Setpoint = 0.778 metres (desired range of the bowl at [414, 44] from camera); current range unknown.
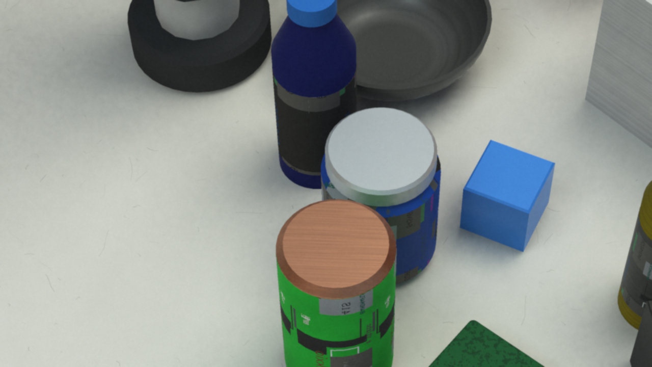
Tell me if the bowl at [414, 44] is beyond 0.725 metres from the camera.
Yes
